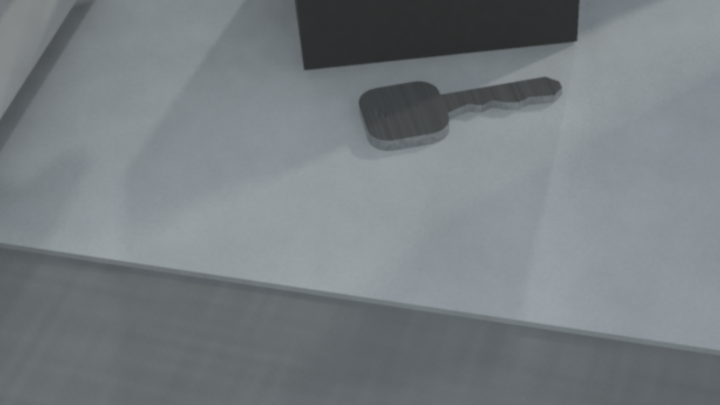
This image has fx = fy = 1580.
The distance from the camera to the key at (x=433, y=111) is 40.6 cm.
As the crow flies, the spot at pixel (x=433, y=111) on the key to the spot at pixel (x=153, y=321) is 9.3 cm.
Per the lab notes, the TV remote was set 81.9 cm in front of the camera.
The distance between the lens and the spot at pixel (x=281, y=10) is 44.7 cm.
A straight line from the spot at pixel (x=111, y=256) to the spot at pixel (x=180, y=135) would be 4.5 cm long.
